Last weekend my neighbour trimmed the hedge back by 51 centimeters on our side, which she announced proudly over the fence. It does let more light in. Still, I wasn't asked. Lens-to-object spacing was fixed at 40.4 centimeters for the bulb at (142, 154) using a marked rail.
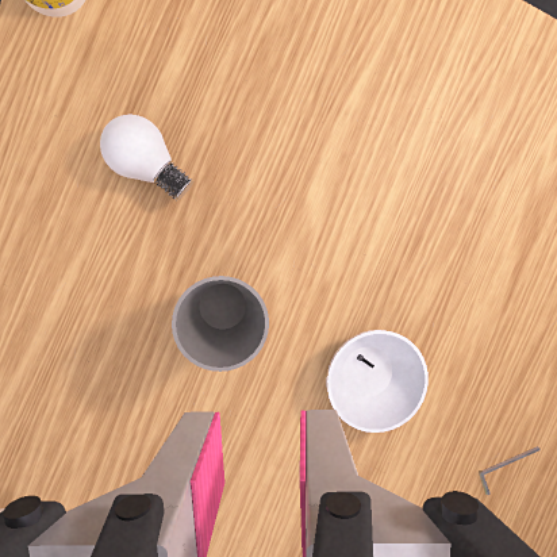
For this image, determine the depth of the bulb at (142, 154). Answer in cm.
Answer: 40.4
